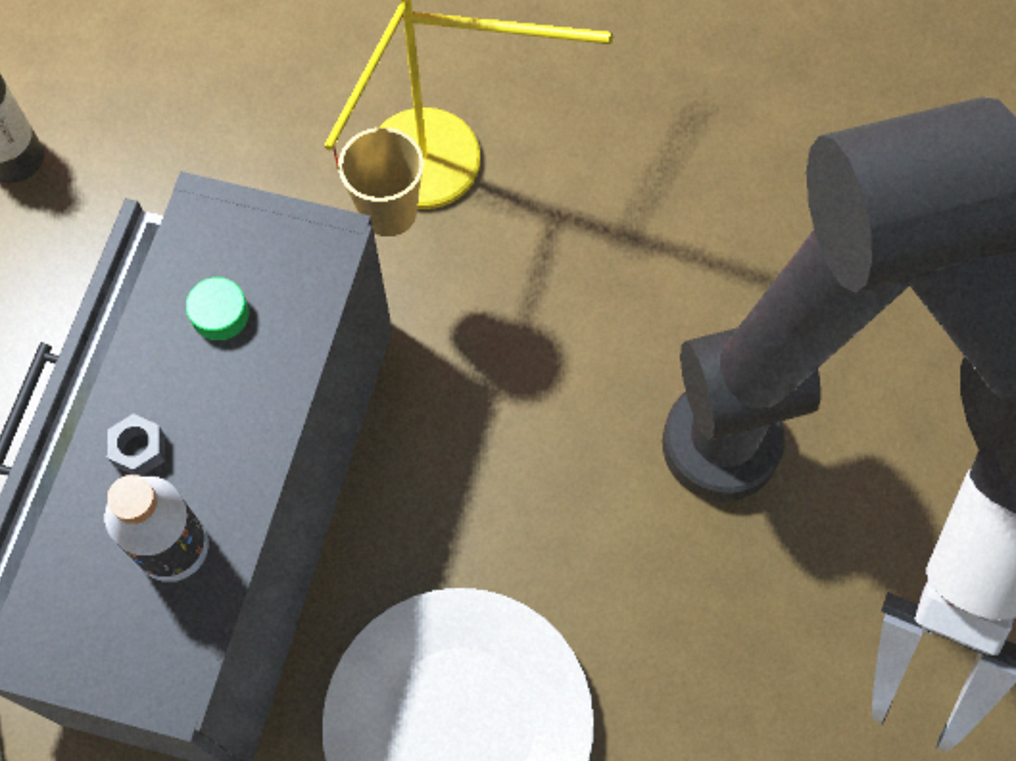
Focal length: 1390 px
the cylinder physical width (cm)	4.4
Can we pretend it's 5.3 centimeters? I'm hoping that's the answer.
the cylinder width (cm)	4.4
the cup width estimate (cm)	6.7
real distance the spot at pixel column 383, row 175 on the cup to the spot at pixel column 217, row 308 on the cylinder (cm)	20
